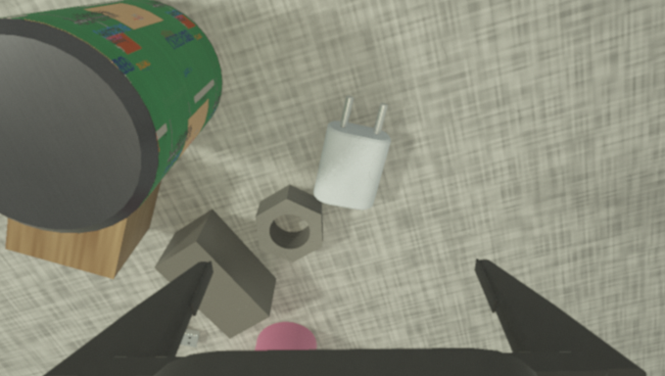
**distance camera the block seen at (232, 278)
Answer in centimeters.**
The camera is 26.2 cm from the block seen at (232, 278).

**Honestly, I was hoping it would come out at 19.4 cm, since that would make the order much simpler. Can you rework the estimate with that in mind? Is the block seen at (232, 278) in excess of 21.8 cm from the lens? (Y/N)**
Y

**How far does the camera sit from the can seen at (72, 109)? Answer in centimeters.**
Depth: 14.6 cm.

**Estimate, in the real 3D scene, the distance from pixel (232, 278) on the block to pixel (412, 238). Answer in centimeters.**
Roughly 11.8 cm in a straight line.

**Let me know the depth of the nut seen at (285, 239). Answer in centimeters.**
28.4 cm.

